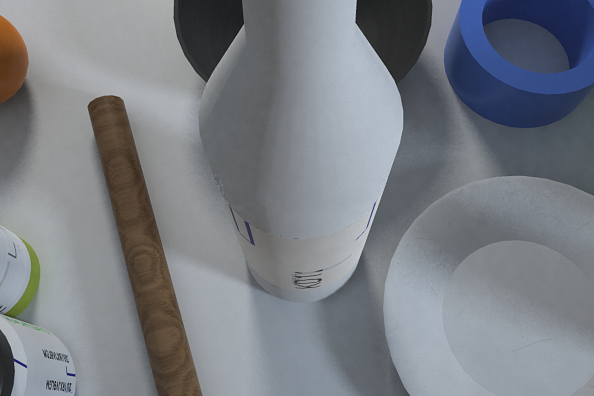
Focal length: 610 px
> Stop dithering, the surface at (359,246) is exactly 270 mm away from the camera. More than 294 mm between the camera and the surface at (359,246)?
no
